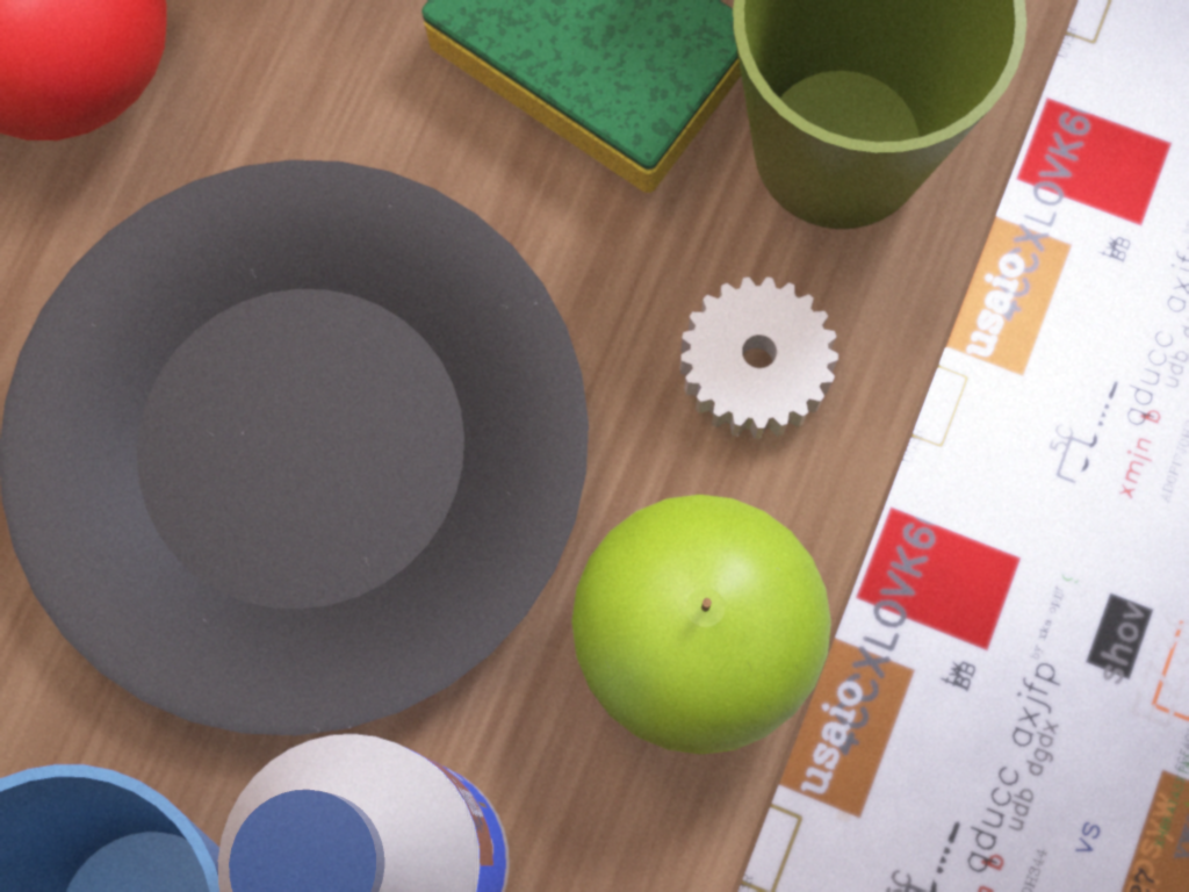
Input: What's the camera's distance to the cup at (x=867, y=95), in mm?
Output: About 593 millimetres.
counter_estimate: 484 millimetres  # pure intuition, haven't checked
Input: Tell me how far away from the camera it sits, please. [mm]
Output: About 593 millimetres.
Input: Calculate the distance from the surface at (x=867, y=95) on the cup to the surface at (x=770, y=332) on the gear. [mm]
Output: About 92 millimetres.
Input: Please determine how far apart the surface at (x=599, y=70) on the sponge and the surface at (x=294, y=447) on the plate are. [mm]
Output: About 154 millimetres.
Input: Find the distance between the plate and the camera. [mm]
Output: About 570 millimetres.
